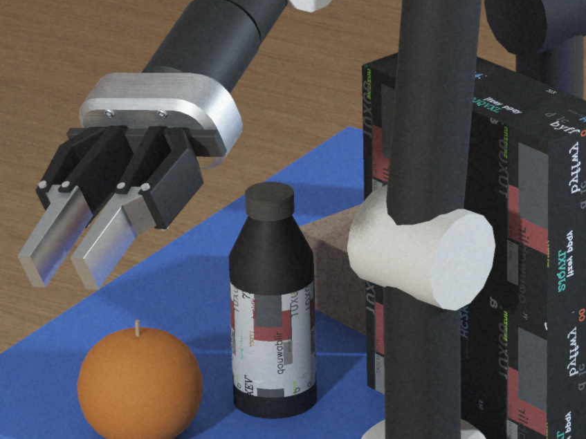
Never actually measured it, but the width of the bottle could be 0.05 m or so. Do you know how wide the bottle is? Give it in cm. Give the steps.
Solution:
Distance from the camera: about 222.7 cm
Edge pixels: (229, 301), (314, 299)
Apparent size = sqrt((314 - 229)^2 + (301 - 299)^2) = 85 px
Focal length: about 3600 px
Actual size = distance from the camera * apparent size / focal length = 222.7 * 85 / 3600 = 5.3 cm
